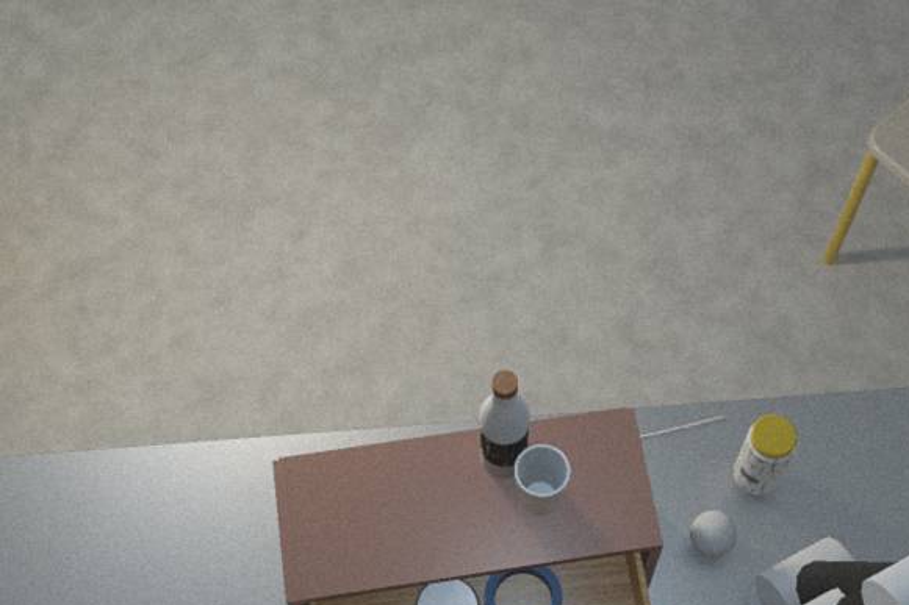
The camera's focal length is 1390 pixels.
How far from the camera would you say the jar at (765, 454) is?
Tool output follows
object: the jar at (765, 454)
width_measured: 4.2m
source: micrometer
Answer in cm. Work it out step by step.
4.2m can't be right, so I'll go by the picture.
Physical size ≈ 6.4 cm
Edge pixels: (744, 444), (786, 465)
Size in the image = √((786 - 744)² + (465 - 444)²) = 47 px
Depth = focal length · physical size / size in the image = 1390 · 6.4 / 47 = 189.3 cm
